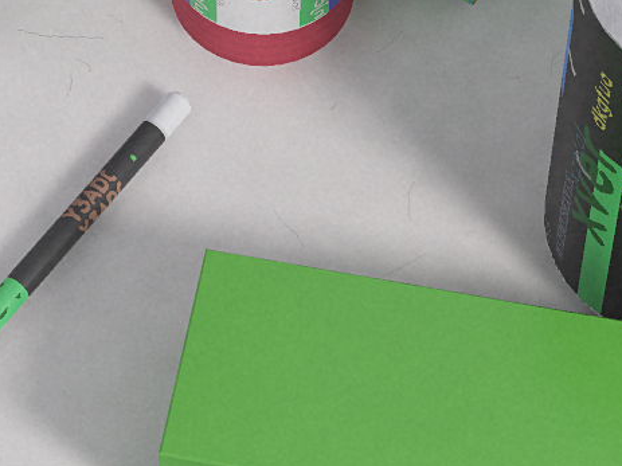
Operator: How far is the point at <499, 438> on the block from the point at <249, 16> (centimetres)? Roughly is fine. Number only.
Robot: 13
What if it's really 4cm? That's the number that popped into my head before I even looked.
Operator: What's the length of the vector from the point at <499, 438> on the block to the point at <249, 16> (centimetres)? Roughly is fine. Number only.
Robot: 13
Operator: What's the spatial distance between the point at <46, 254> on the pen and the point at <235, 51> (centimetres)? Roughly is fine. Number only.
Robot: 7
